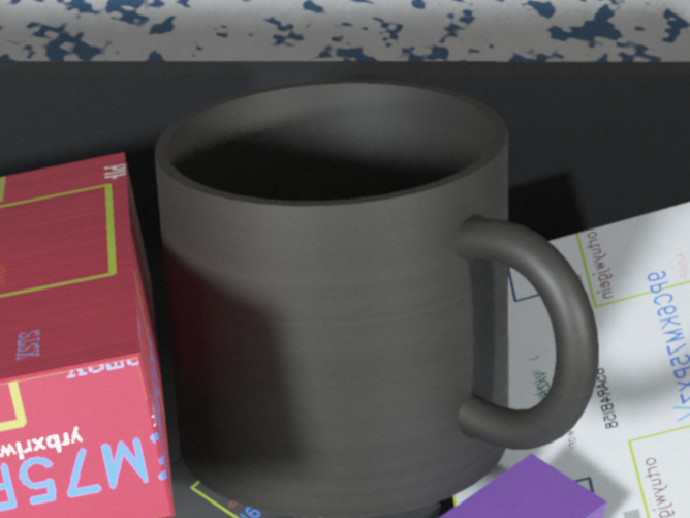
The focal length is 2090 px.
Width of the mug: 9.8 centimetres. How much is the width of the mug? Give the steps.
True size ≈ 9.8 cm (as stated)
Answer: 9.8 cm
